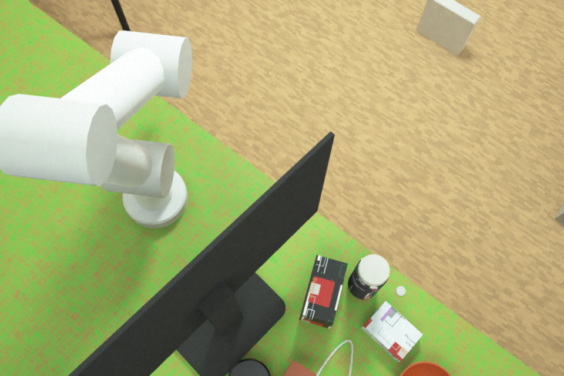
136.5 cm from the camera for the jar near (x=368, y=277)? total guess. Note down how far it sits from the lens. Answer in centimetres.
99.1
